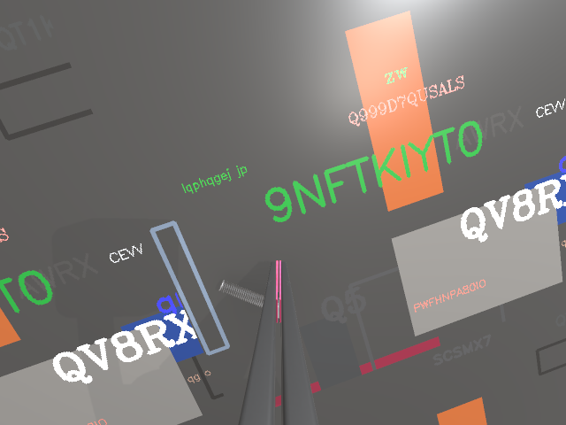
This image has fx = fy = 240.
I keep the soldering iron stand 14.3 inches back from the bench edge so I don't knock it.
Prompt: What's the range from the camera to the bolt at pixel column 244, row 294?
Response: 4.9 inches.

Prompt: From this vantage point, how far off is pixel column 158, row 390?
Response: 5.4 inches.

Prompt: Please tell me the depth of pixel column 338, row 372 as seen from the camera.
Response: 5.7 inches.

